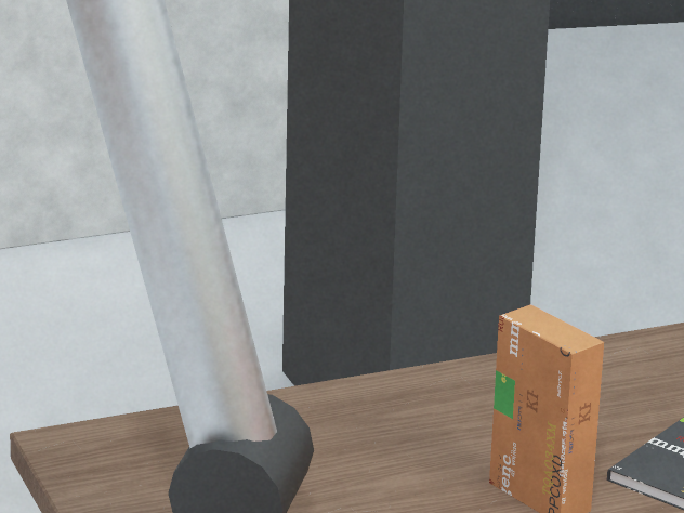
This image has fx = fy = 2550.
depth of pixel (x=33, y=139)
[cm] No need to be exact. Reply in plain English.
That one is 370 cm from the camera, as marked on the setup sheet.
370 cm, going by the figure you gave.

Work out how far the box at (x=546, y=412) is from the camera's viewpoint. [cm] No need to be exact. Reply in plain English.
That's 173 cm.

